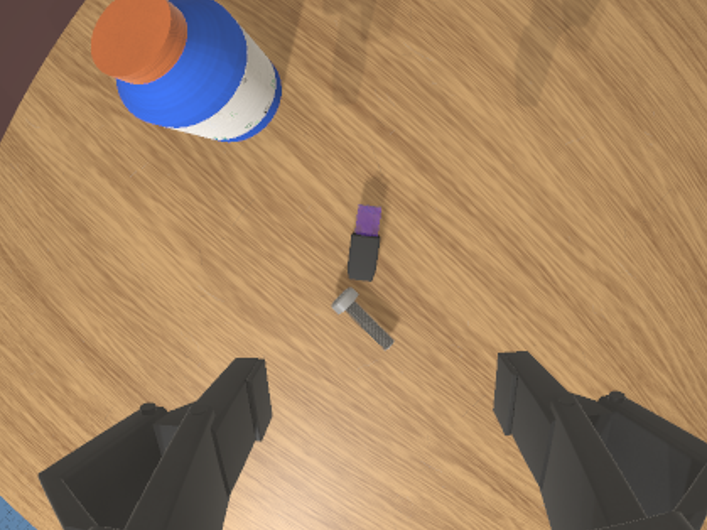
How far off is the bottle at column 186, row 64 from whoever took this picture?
12.8 centimeters
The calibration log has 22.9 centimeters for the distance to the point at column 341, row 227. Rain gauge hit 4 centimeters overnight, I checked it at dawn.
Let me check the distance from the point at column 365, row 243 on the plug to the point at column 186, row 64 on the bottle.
12.2 centimeters
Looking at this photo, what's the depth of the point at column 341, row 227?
22.9 centimeters
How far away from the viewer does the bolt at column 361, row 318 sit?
22.6 centimeters
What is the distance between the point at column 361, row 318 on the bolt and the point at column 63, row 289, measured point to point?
19.9 centimeters
